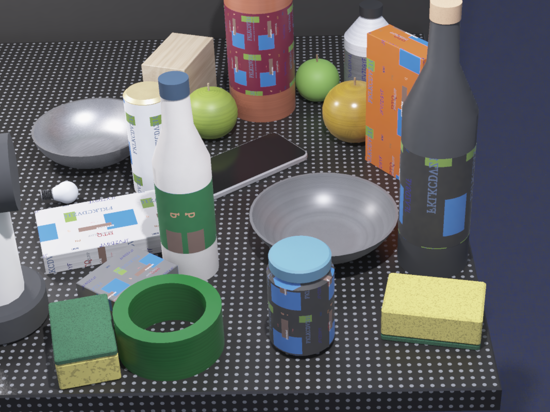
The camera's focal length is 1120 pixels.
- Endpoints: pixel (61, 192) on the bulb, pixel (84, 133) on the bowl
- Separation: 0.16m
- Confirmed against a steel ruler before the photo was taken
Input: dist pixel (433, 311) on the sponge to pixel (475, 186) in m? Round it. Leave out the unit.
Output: 1.52
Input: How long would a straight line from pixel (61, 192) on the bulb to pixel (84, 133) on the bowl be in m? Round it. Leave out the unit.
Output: 0.16
